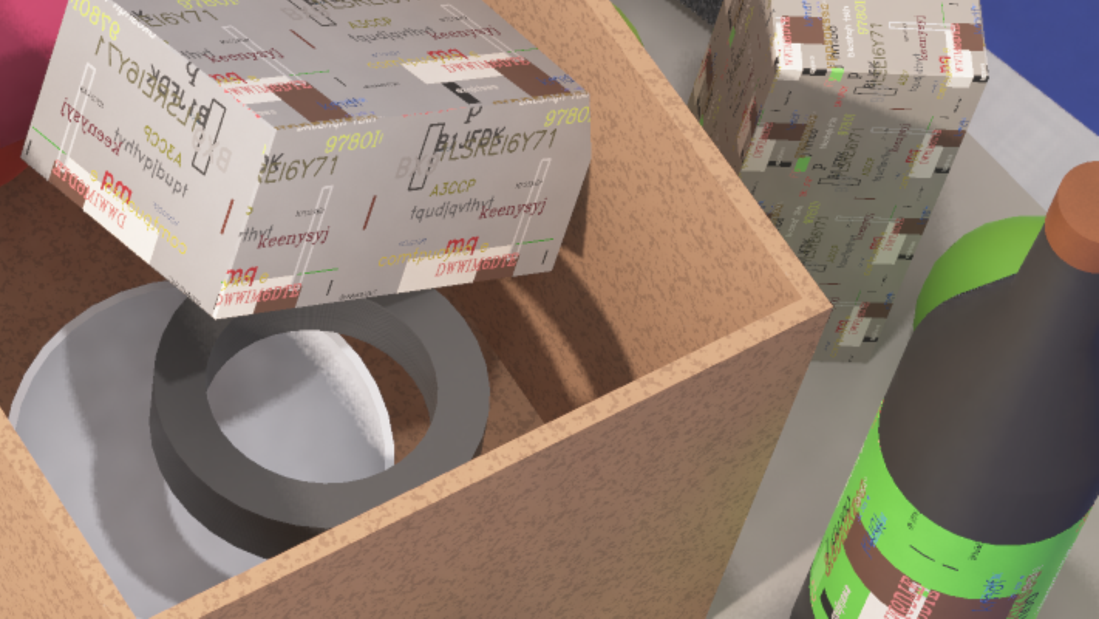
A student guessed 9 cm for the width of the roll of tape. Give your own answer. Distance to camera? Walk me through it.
True size ~ 11.0 cm
Endpoints: (151, 431), (487, 418)
Size in pixels = sqrt((487 - 151)**2 + (431 - 418)**2) = 336 px
Focal length ~ 5800 px
Distance = focal length * true size / size in pixels = 5800 * 11.0 / 336 = 189.9 cm
